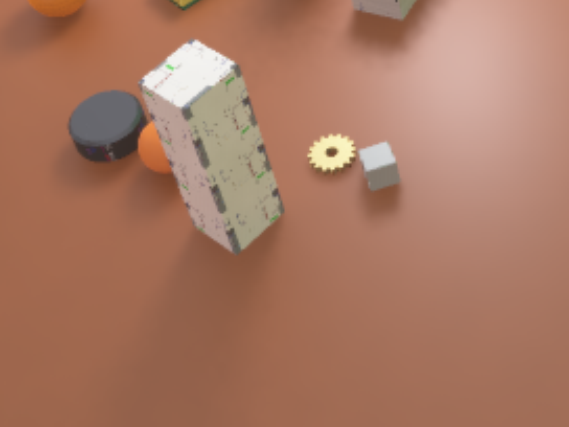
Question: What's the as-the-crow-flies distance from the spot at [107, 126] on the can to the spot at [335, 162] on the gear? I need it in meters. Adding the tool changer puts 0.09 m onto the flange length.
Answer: 0.26 m

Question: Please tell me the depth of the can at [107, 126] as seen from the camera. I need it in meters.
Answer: 1.52 m

